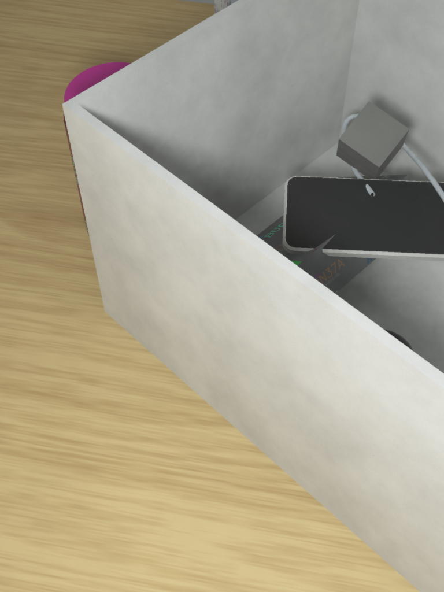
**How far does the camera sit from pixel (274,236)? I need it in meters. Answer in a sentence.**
It's 0.664 m away.

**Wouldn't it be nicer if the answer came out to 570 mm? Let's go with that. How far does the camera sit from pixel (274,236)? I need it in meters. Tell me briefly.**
0.664 m.

